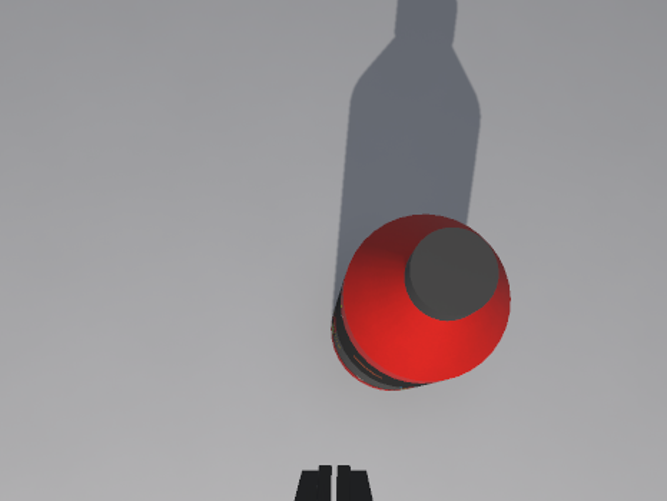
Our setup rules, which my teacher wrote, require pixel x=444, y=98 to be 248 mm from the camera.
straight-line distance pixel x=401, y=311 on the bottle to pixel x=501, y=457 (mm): 172
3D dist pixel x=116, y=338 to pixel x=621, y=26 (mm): 359
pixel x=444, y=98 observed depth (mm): 430
